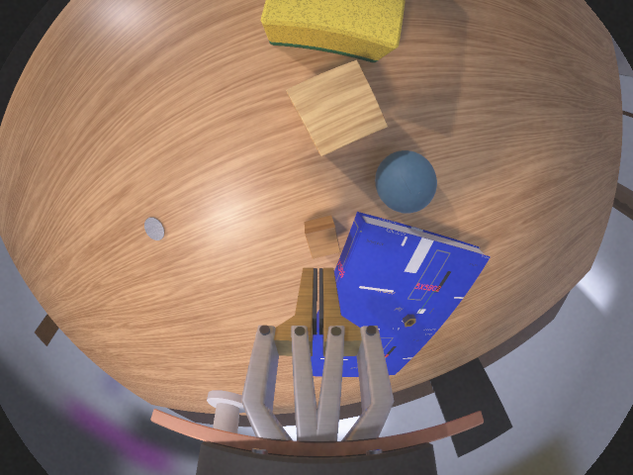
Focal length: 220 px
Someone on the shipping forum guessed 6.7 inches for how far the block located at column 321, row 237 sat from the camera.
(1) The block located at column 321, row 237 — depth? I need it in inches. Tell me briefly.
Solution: Close to 6.1 inches.
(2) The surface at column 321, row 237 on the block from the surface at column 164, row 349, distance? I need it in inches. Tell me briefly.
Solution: About 12.2 inches, straight-line.
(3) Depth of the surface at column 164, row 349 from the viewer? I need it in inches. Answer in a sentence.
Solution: I'd say 10.1 inches.
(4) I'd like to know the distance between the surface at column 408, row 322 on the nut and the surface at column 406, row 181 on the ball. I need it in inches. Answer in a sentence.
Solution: My estimate is 6.3 inches.
